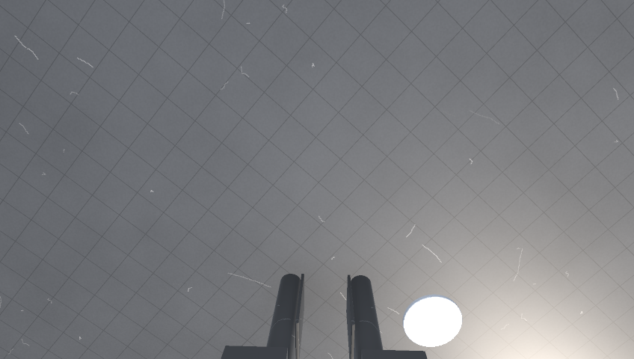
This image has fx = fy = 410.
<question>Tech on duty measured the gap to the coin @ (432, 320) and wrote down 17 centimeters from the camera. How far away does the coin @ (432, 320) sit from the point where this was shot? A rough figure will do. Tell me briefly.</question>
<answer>17 centimeters.</answer>
